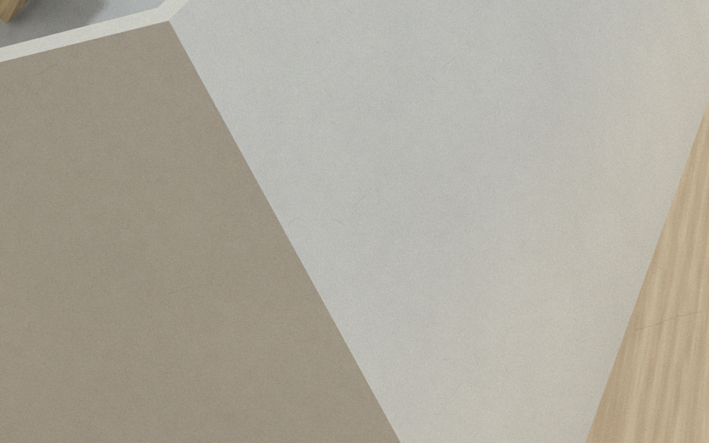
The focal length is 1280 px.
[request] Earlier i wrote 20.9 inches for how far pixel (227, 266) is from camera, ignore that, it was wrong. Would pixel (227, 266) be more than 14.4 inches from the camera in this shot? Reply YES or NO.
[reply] NO
